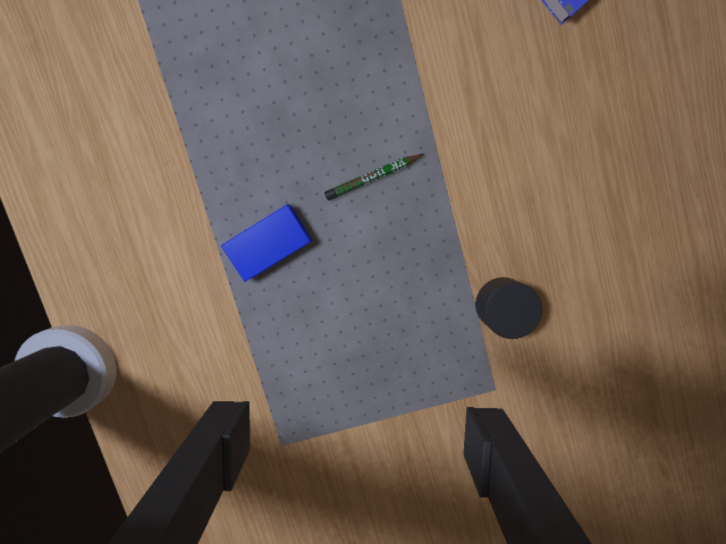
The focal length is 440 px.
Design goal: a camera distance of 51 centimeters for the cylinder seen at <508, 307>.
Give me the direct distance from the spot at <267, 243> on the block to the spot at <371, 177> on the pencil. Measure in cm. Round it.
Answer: 12
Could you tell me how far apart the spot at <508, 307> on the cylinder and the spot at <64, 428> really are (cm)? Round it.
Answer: 63
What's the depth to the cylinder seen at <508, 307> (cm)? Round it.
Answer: 40
